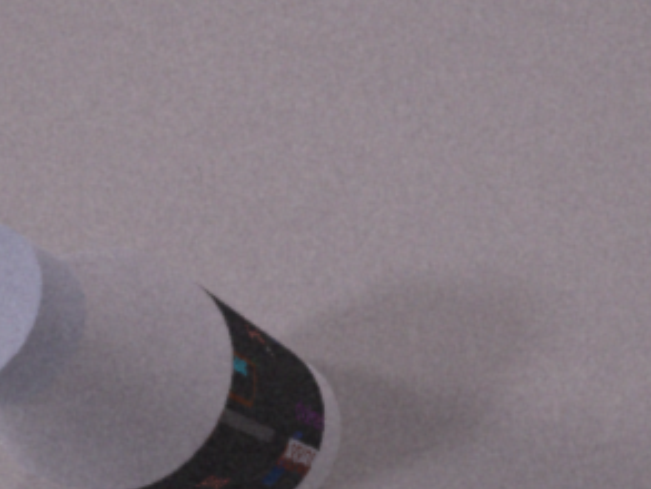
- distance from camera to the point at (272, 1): 0.332 meters
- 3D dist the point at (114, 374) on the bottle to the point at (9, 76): 0.22 meters
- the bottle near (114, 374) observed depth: 0.172 meters
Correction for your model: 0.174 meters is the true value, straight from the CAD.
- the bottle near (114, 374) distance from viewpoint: 0.174 meters
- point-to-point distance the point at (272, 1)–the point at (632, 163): 0.145 meters
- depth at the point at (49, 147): 0.344 meters
